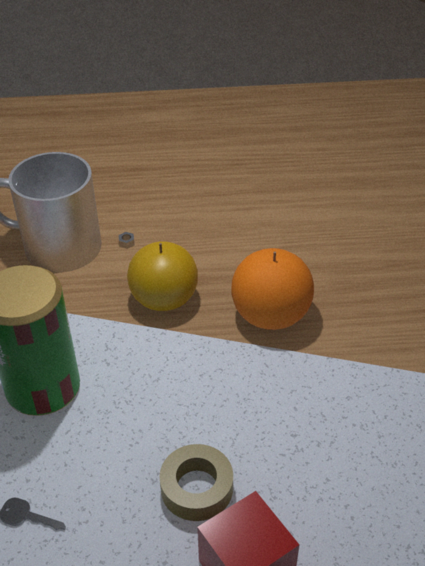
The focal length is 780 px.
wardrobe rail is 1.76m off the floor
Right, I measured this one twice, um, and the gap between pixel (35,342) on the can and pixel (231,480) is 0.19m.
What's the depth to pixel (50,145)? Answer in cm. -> 99.2
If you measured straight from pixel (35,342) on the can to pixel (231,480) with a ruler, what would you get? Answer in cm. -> 19
